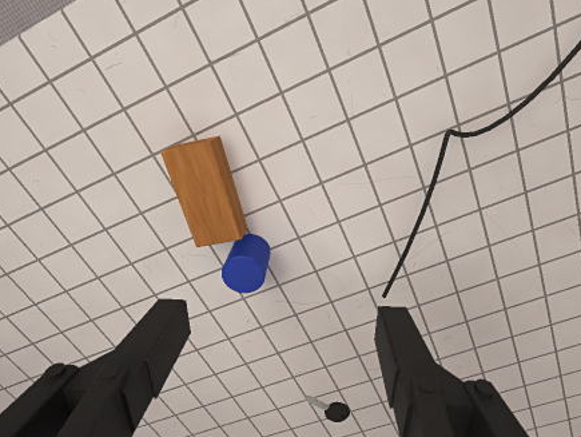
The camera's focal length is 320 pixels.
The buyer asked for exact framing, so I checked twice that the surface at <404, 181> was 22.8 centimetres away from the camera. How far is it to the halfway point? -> That would be 11.4 centimetres.
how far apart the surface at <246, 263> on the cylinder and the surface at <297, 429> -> I get 23.2 centimetres.
